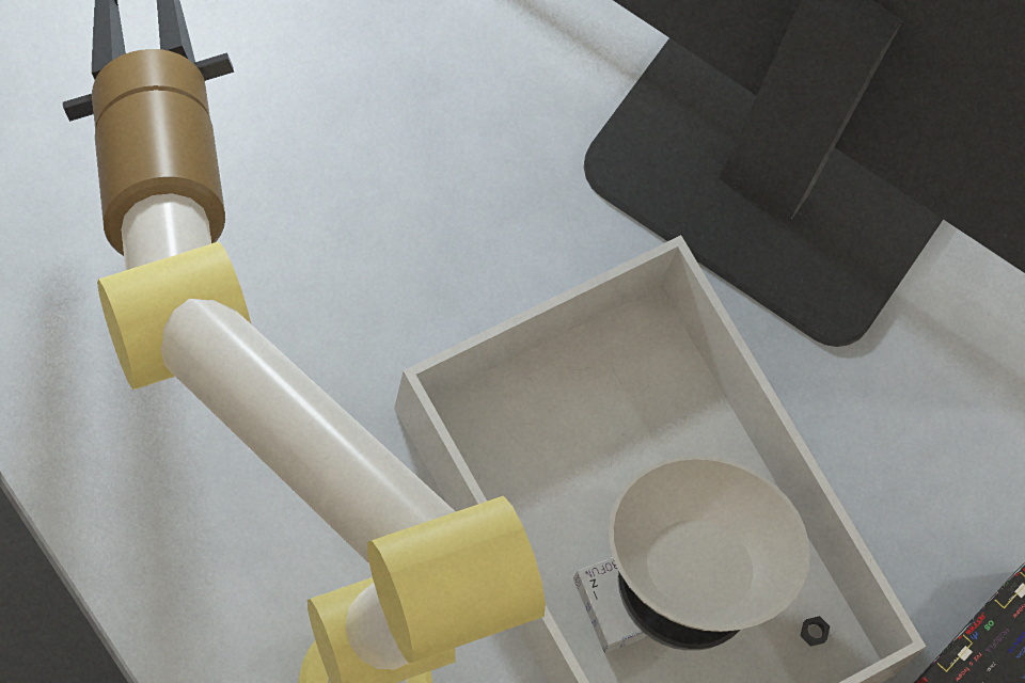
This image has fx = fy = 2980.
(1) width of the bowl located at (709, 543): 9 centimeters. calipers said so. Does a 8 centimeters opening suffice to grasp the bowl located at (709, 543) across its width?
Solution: No.
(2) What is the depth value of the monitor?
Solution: ~132 centimeters.
